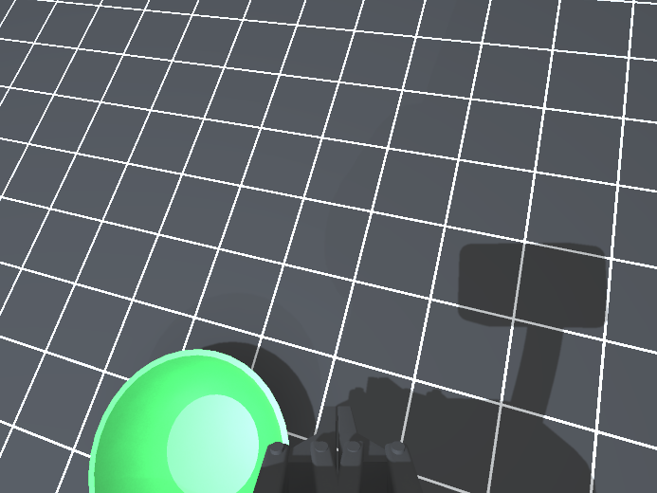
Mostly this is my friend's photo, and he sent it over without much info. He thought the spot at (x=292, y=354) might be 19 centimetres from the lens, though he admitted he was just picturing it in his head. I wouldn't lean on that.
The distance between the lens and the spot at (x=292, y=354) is 22.2 centimetres.
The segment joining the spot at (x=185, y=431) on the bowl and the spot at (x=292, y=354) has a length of 7.4 centimetres.
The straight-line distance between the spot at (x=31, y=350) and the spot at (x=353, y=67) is 29 centimetres.
